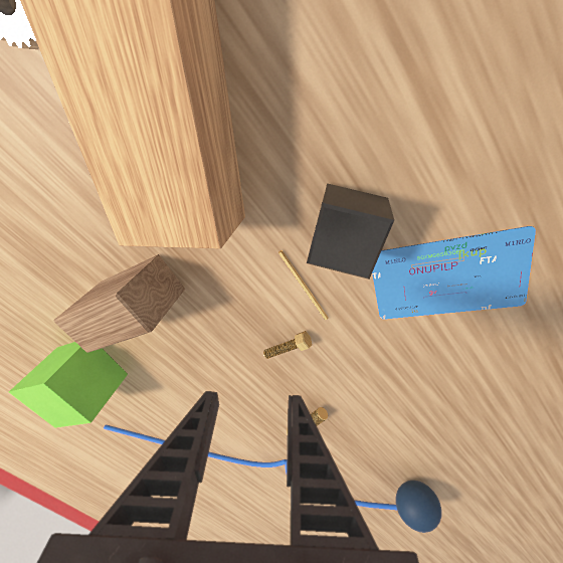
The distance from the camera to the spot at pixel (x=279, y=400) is 291 mm.
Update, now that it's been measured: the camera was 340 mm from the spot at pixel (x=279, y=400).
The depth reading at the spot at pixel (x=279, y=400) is 340 mm.
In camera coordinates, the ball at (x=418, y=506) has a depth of 341 mm.
